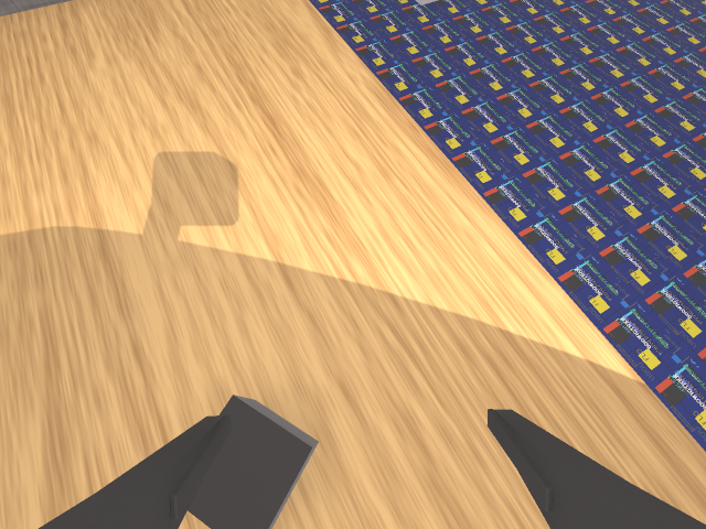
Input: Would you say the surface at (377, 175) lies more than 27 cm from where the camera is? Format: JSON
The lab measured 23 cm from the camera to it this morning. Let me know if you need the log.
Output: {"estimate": false}
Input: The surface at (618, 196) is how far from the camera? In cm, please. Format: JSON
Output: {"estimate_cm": 100}
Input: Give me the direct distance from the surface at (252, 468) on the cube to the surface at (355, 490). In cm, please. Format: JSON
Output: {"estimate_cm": 6}
